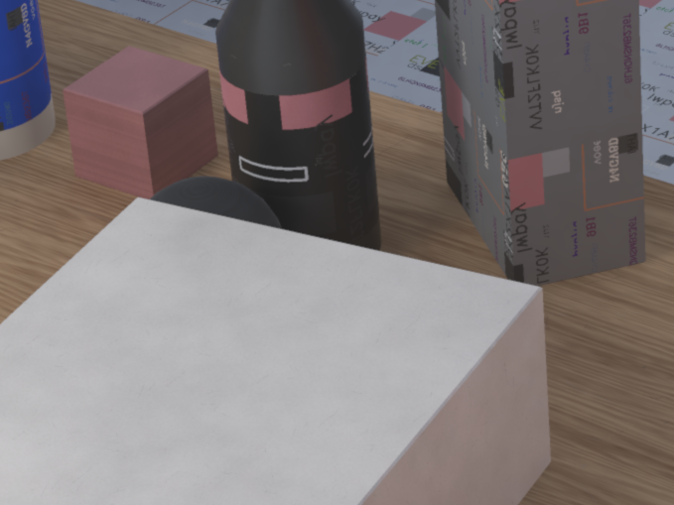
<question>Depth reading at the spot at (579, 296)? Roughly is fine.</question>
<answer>1.21 m</answer>
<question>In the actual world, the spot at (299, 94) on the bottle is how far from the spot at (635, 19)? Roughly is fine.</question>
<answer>0.14 m</answer>
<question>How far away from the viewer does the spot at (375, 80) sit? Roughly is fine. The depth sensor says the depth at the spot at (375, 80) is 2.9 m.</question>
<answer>2.9 m</answer>
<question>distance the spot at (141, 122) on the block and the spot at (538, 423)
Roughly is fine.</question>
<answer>0.27 m</answer>
